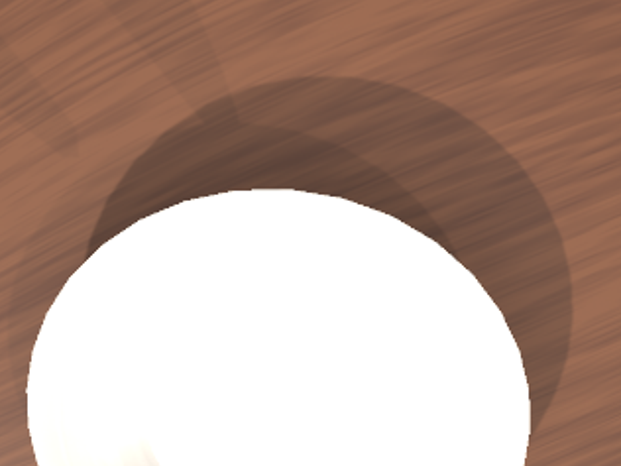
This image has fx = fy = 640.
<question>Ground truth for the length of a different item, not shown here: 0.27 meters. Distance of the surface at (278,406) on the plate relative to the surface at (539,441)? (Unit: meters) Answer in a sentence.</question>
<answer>The Euclidean distance from the surface at (278,406) on the plate to the surface at (539,441) measures 0.09 meters.</answer>
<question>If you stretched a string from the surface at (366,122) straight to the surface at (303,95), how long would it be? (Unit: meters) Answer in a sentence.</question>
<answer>A string stretched from the surface at (366,122) to the surface at (303,95) would measure 0.02 meters.</answer>
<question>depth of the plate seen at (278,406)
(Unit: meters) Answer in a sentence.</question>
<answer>Along the camera's viewing axis, the plate seen at (278,406) is 0.19 meters out.</answer>
